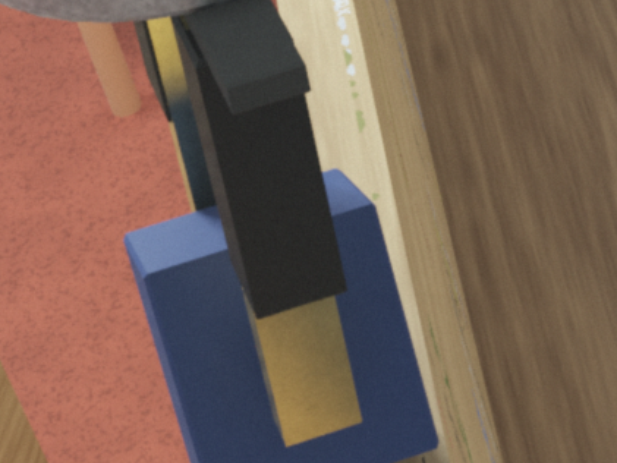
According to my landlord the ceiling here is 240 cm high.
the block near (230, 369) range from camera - 50.8 cm
